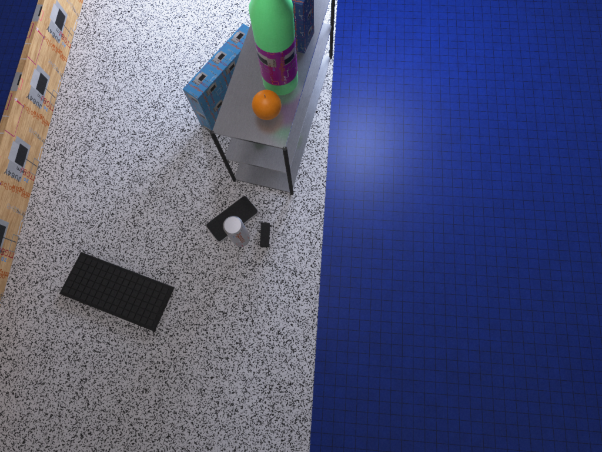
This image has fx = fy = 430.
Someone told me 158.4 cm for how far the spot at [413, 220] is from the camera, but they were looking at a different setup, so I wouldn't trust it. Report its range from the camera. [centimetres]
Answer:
About 197.3 cm.
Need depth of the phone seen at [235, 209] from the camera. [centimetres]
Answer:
About 127.4 cm.
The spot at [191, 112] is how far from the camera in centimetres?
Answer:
About 138.5 cm.
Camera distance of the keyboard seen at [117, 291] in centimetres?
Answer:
About 121 cm.
